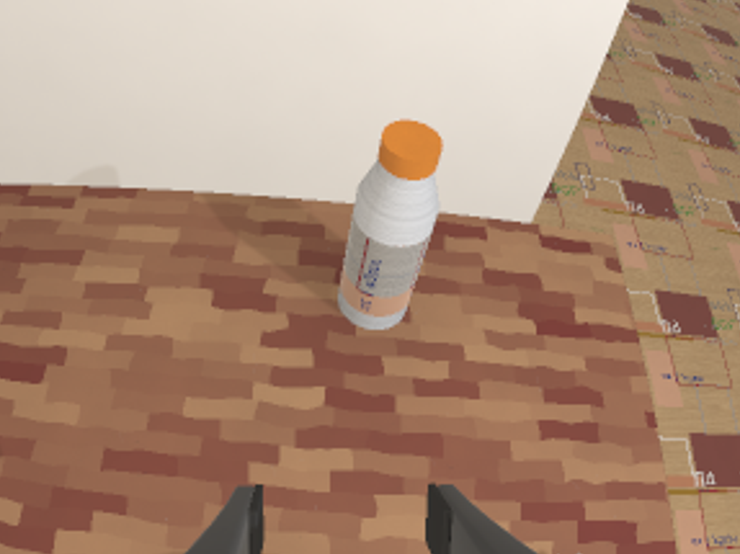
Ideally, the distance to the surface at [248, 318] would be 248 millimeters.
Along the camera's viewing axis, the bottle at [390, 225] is 339 millimeters out.
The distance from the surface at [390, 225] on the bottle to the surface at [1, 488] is 255 millimeters.
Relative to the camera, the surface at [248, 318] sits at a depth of 406 millimeters.
